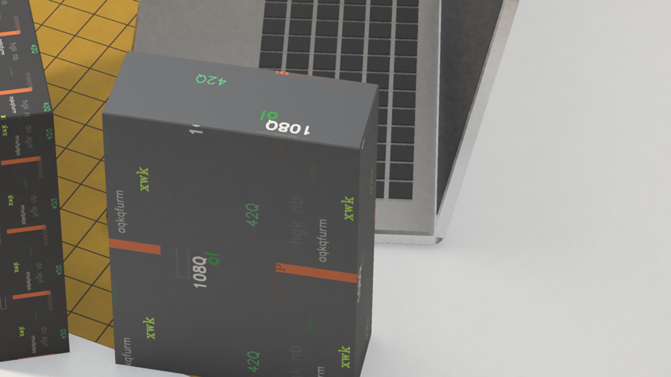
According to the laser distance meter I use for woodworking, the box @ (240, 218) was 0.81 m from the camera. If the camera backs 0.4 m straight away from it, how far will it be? It works out to 1.21 m.
